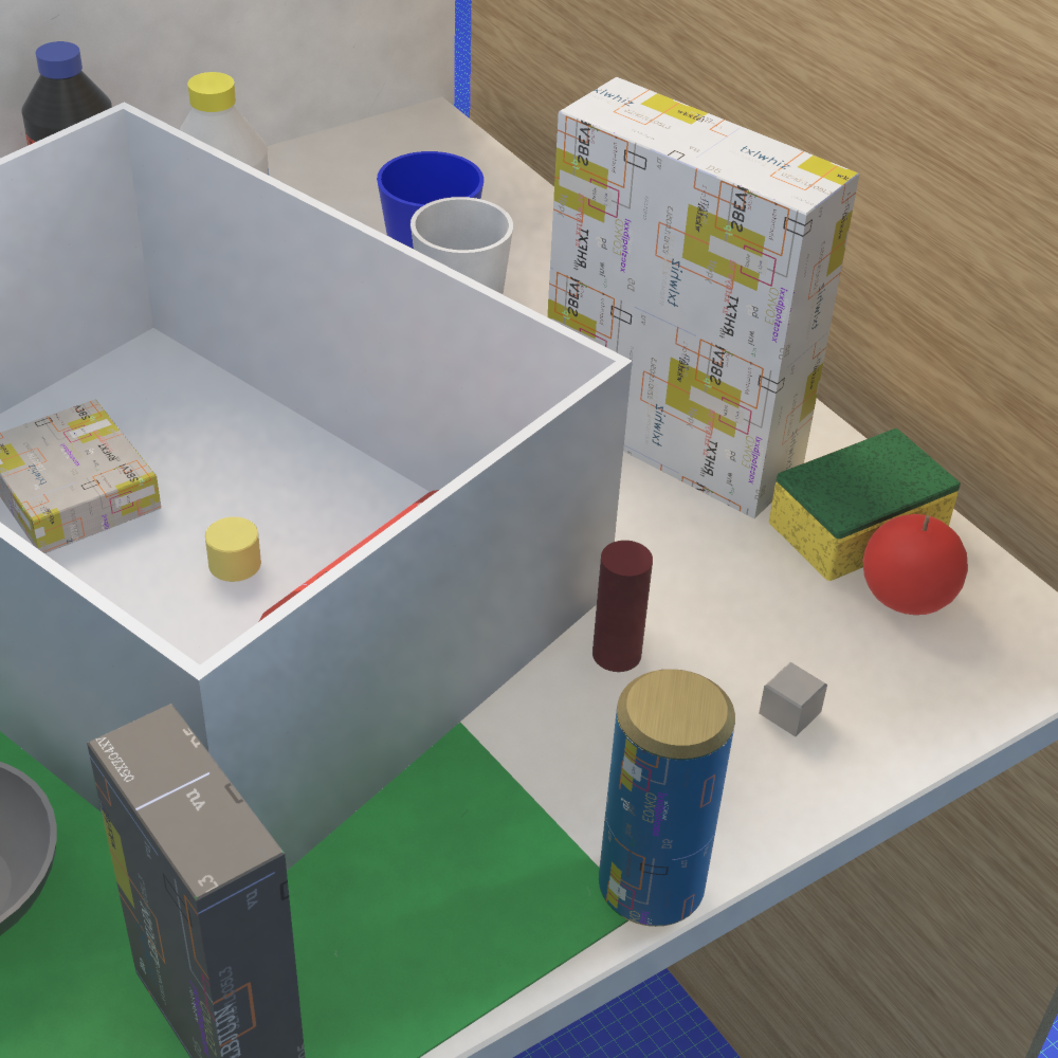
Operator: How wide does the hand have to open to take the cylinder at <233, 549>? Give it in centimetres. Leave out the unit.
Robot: 3
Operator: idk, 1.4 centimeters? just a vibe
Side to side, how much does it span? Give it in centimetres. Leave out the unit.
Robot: 3
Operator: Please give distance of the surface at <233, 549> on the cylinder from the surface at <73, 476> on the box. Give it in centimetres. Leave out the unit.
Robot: 11.7
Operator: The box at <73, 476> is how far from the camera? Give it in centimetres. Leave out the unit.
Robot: 100.5
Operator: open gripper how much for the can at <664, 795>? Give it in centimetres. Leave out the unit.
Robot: 5.2
